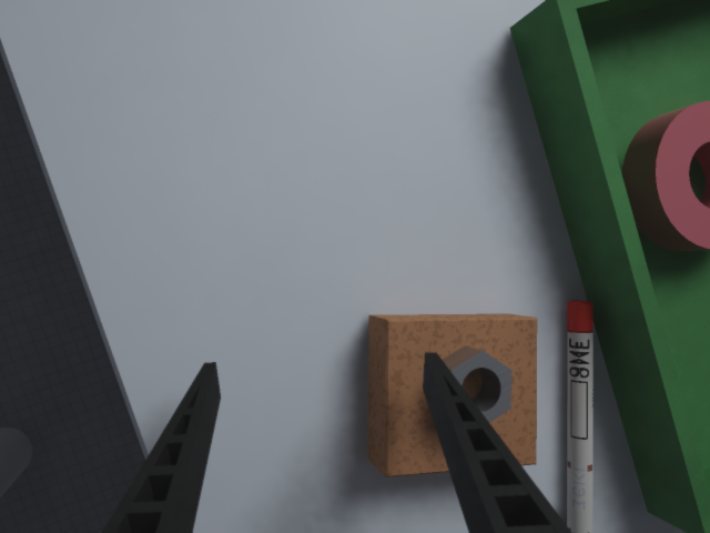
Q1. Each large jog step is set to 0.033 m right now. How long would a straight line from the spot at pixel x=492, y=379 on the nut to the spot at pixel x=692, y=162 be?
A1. 0.164 m

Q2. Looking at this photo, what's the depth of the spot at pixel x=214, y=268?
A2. 0.207 m

